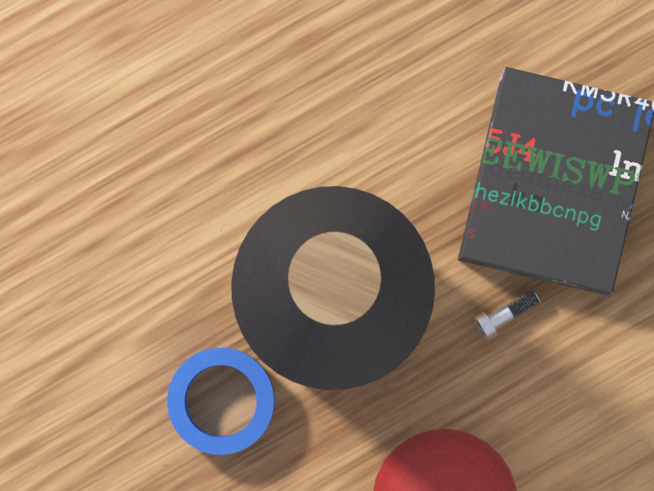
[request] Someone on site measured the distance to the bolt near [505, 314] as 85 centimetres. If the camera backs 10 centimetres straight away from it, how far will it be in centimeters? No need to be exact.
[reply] Going by the figure you gave, it's 95 centimetres.
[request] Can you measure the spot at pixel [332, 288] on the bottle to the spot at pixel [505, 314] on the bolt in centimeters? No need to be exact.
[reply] It comes to 24 centimetres.
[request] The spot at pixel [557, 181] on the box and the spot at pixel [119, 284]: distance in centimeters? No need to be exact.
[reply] 16 centimetres
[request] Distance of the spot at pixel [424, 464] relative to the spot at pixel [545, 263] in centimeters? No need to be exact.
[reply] I get 9 centimetres.
